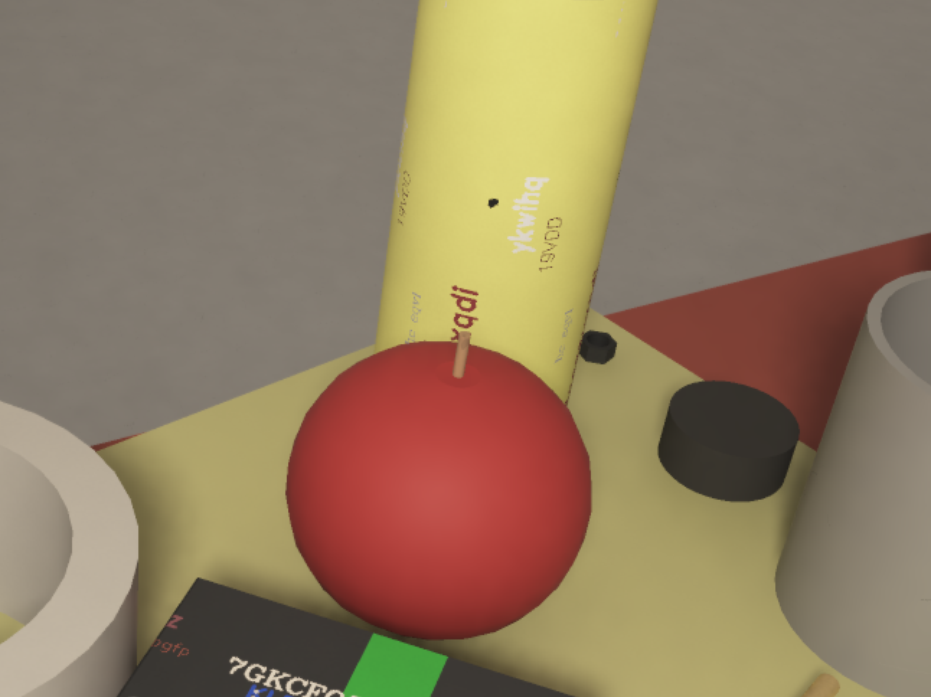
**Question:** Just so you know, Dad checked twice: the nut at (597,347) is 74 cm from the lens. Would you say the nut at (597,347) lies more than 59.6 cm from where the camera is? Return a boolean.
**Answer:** true

